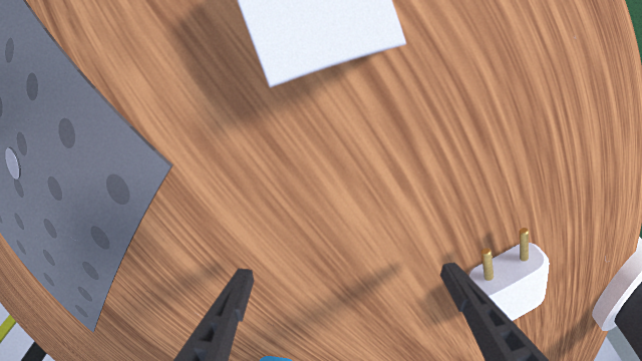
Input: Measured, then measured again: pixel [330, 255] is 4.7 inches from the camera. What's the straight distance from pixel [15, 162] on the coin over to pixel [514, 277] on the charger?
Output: It comes to 12.2 inches.
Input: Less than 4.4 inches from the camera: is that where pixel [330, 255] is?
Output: No.
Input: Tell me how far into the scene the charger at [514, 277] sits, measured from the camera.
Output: That's 3.9 inches.
